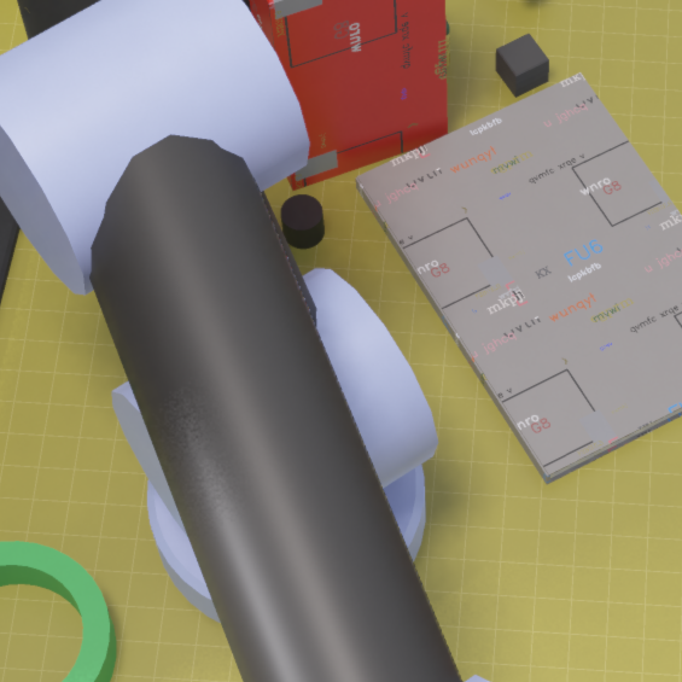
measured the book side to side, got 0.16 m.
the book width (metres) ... 0.16
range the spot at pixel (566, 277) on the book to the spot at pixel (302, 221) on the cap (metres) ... 0.16
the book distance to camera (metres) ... 1.37
